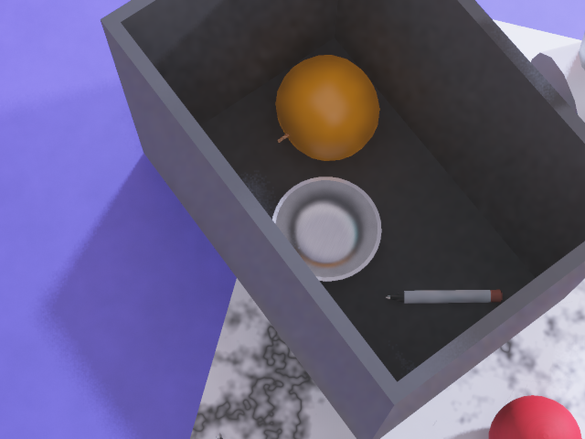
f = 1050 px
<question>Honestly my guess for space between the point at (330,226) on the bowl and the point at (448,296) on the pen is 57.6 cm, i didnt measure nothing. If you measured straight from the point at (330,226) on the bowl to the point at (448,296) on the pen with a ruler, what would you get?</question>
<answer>The straight-line distance between the point at (330,226) on the bowl and the point at (448,296) on the pen is 10.9 cm.</answer>
